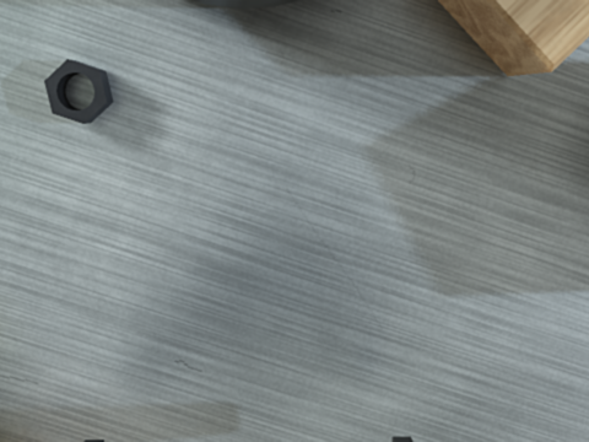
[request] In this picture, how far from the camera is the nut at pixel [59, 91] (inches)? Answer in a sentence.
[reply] The depth of the nut at pixel [59, 91] is 6.5 inches.
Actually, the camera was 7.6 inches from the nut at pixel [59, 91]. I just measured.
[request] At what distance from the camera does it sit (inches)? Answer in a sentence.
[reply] The distance between the lens and the nut at pixel [59, 91] is 7.6 inches.
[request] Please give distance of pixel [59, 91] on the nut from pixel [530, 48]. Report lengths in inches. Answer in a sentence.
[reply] Measured point to point, pixel [59, 91] on the nut and pixel [530, 48] are 4.7 inches apart.
